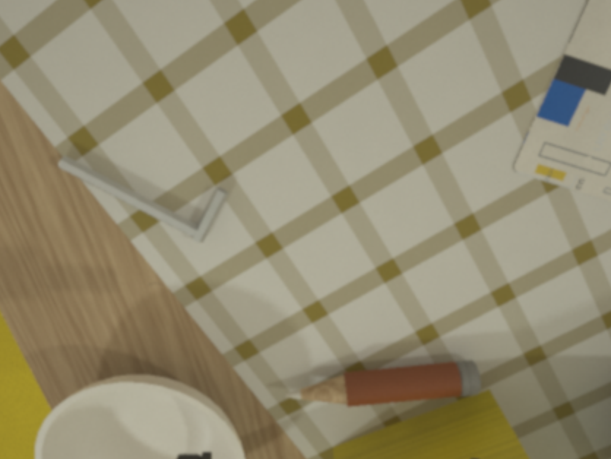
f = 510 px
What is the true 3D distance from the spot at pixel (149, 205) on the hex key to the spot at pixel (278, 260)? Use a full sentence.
The segment joining the spot at pixel (149, 205) on the hex key and the spot at pixel (278, 260) has a length of 5.7 cm.
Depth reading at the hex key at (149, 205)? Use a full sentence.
The z-distance from the camera to the hex key at (149, 205) is 20.5 cm.
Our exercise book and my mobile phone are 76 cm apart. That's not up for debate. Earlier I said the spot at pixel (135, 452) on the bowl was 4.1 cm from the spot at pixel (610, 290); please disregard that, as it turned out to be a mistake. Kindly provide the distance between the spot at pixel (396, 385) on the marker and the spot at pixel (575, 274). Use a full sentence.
Measured point to point, the spot at pixel (396, 385) on the marker and the spot at pixel (575, 274) are 9.2 cm apart.
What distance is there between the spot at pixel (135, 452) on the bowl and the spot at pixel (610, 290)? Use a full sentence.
The direct distance between the spot at pixel (135, 452) on the bowl and the spot at pixel (610, 290) works out to 23.7 cm.
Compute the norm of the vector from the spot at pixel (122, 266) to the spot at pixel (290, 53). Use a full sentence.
The straight-line distance between the spot at pixel (122, 266) and the spot at pixel (290, 53) is 11.2 cm.
